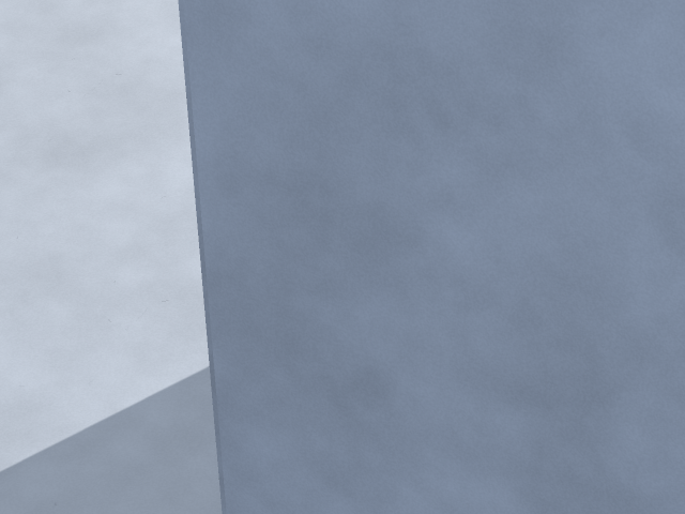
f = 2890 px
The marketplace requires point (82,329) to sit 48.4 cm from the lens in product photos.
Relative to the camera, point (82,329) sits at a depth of 112.1 cm.
